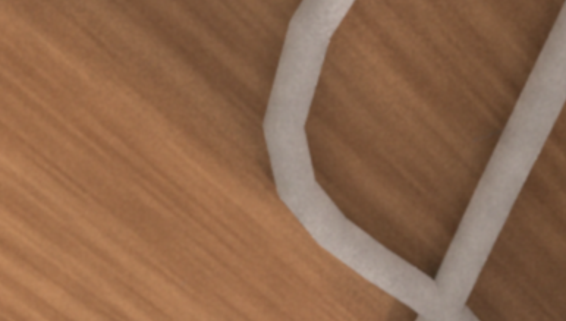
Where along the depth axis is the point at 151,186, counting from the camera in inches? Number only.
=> 5.6
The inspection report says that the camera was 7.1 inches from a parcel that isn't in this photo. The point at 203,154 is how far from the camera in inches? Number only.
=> 5.5
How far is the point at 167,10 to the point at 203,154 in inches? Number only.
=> 1
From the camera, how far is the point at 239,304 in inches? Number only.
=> 6.1
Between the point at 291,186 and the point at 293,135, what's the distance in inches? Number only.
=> 0.4
